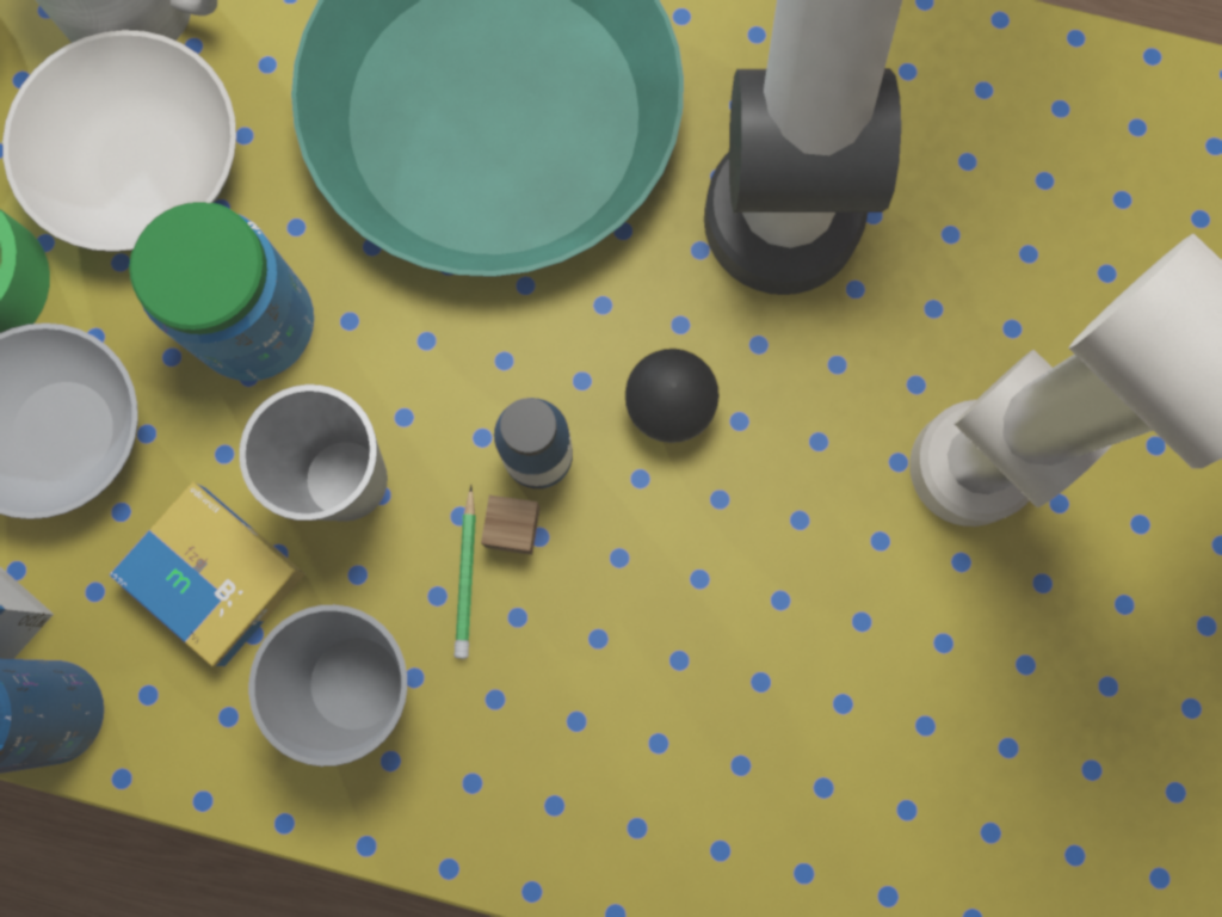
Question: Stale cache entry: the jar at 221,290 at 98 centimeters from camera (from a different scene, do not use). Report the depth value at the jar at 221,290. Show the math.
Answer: Real size ≈ 7.4 cm
Edges: (174, 339), (270, 244)
Size in the image = sqrt((270 - 174)^2 + (339 - 244)^2) = 135 px
Focal length ≈ 1300 px
Distance from the camera = focal length * real size / size in the image = 1300 * 7.4 / 135 = 71.3 cm
